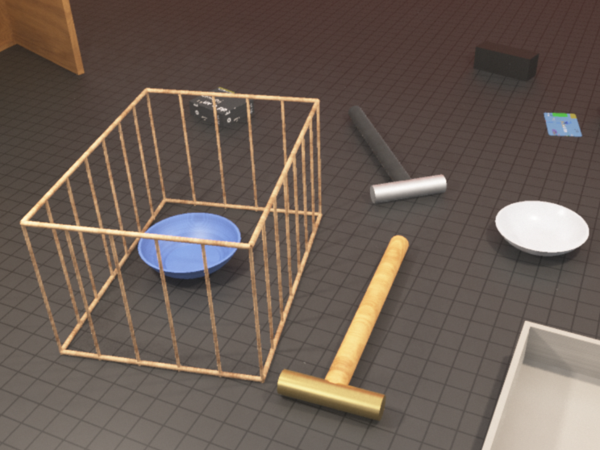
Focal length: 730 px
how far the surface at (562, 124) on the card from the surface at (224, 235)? approx. 64.9 cm
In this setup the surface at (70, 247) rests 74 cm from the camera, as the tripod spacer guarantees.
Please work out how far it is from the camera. 74 cm
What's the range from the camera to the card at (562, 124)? approx. 126.5 cm
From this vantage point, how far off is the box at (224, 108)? approx. 130.2 cm
